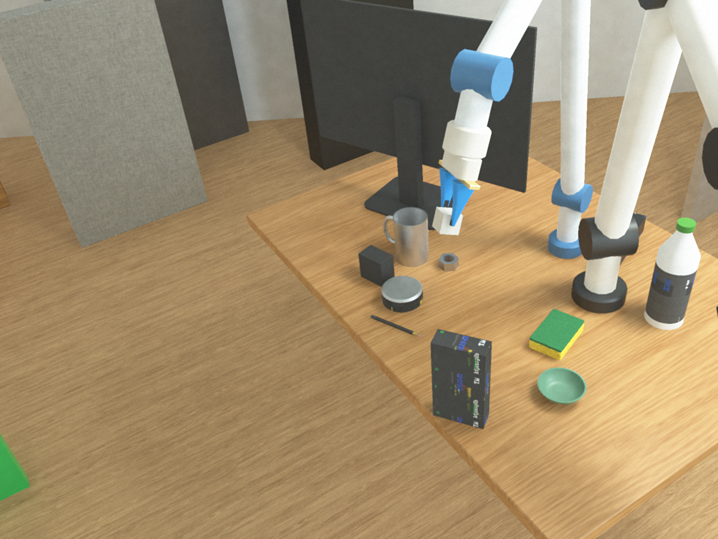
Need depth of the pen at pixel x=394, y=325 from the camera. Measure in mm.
1362
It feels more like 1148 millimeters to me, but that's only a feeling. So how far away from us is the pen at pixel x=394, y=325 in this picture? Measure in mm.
1362
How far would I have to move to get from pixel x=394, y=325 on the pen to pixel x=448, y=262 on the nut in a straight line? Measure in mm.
214
